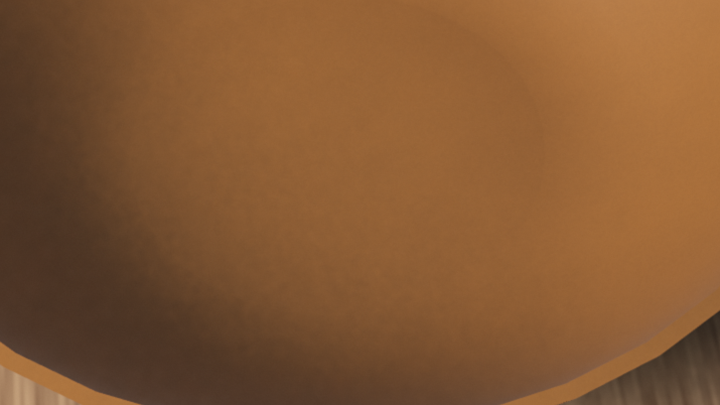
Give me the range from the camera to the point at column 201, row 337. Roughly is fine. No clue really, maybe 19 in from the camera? roughly 17 in
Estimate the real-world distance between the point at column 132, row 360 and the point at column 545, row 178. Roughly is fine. roughly 3 in
